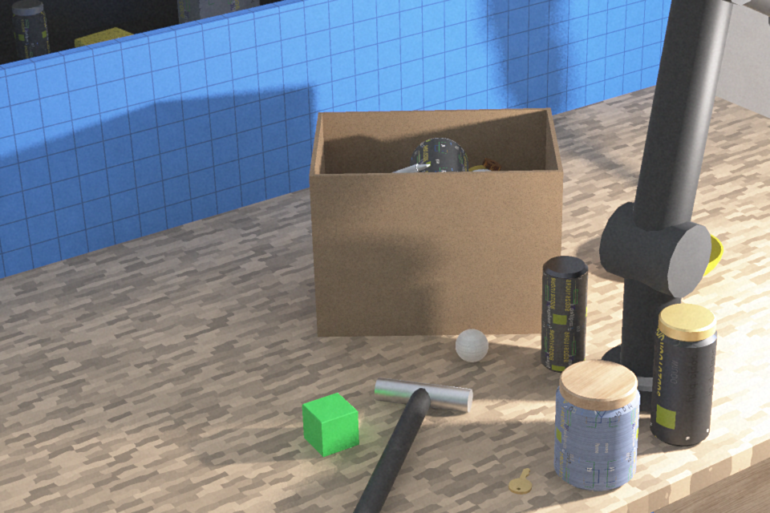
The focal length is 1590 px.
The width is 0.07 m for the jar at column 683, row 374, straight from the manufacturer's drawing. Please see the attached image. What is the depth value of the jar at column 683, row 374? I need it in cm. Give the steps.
Actual span = 7.0 cm, as given
Edges: (652, 373), (714, 377)
Span in the image = √((714 - 652)² + (377 - 373)²) = 62 px
Distance = focal length × actual span / span in the image = 1590 × 7.0 / 62 = 179.5 cm
